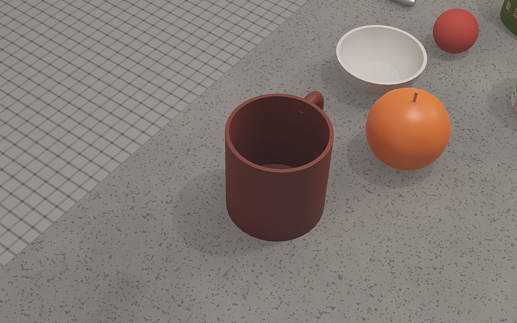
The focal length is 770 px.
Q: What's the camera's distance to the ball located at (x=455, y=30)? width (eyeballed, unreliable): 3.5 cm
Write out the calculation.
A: Physical size ≈ 4.2 cm
Edges: (432, 31), (478, 31)
Size in pixels = 478 - 432 = 46 px
Depth = focal length × physical size / size in pixels = 770 × 4.2 / 46 = 70.3 cm
